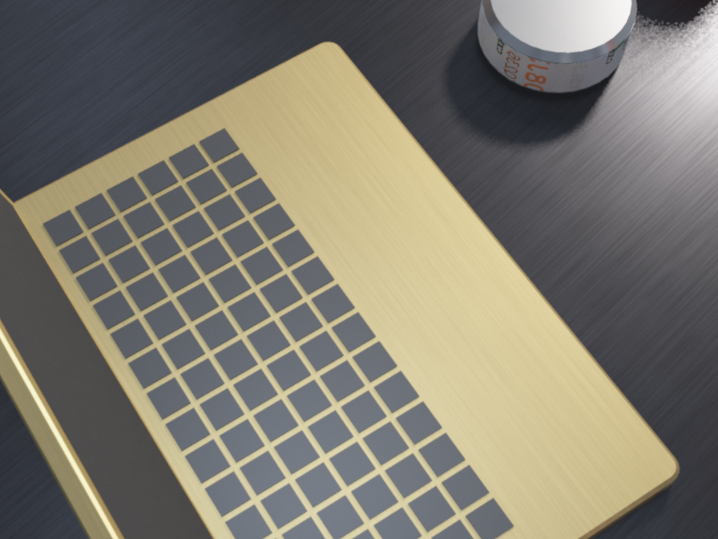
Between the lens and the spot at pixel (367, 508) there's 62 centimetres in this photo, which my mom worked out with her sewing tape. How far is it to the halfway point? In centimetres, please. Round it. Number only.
31
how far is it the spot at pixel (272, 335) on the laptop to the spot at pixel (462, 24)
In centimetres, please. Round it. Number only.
25
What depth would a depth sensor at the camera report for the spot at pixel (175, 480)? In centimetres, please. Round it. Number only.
61
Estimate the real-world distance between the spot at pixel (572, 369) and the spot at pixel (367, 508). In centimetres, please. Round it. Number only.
14
